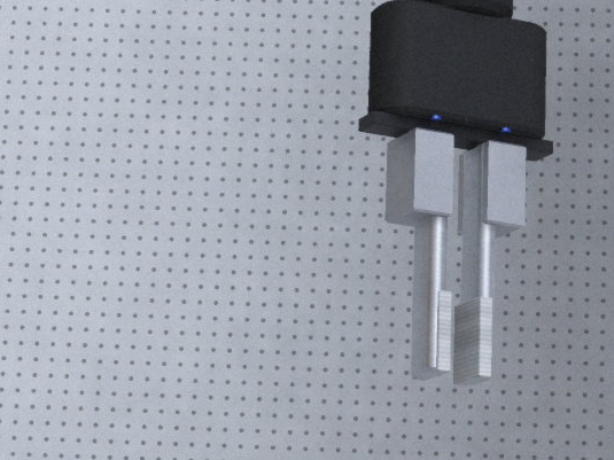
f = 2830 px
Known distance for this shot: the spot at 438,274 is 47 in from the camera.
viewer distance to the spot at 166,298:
76 in
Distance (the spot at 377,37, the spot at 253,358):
29 in
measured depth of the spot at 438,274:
47 in
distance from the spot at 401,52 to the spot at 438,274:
4 in
